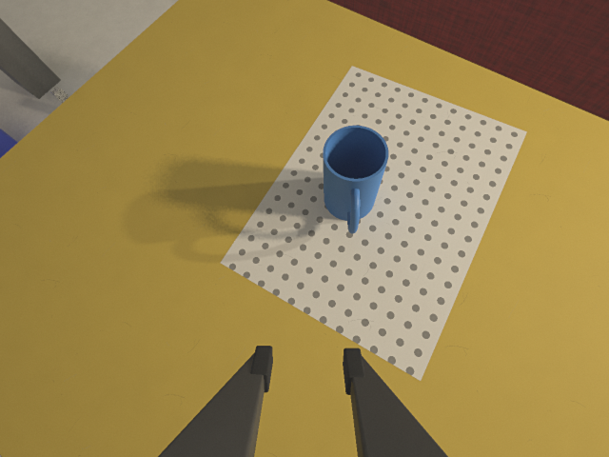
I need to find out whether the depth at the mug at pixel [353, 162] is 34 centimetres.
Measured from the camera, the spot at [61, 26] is 199.4 centimetres away.
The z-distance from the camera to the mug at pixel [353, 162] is 44.2 centimetres.
